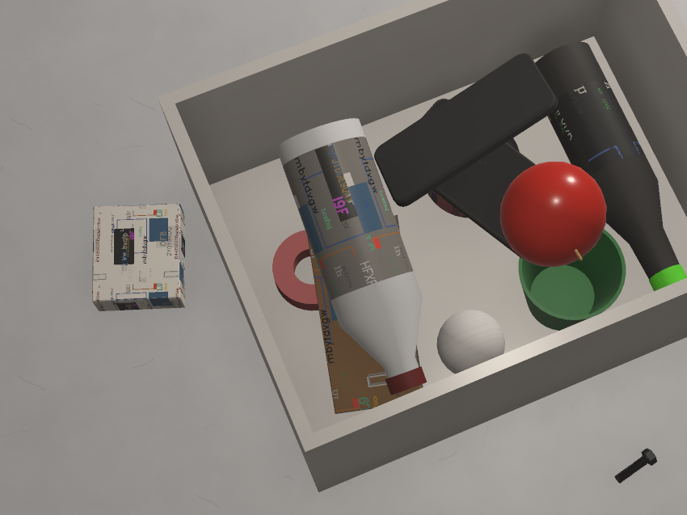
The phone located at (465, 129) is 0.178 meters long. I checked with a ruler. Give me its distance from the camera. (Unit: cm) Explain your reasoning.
Actual size = 17.8 cm (from the question)
Edges: (385, 180), (543, 78)
Size in pixels = √((543 − 385)² + (180 − 78)²) = 188 px
Focal length ≈ 1390 px
Depth = focal length × actual size / size in pixels = 1390 × 17.8 / 188 = 131.6 cm
